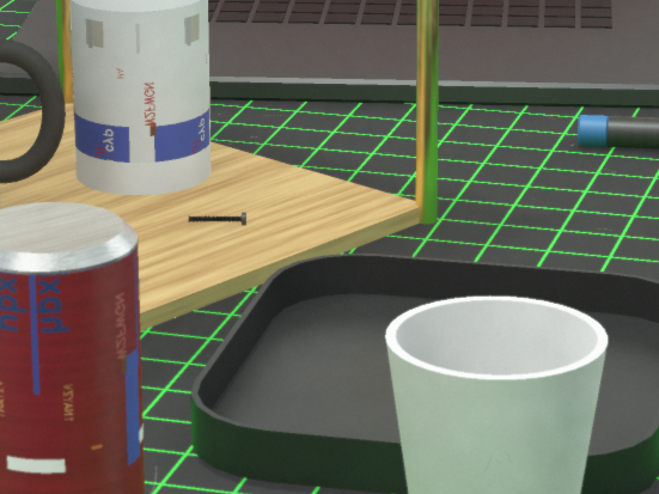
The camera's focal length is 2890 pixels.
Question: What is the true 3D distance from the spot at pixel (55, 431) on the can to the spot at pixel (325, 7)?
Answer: The straight-line distance between the spot at pixel (55, 431) on the can and the spot at pixel (325, 7) is 72 cm.

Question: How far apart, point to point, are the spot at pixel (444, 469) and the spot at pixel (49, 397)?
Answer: A string stretched from the spot at pixel (444, 469) to the spot at pixel (49, 397) would measure 14 cm.

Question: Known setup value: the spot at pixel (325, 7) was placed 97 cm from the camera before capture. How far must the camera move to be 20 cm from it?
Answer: It works out to 77 cm.

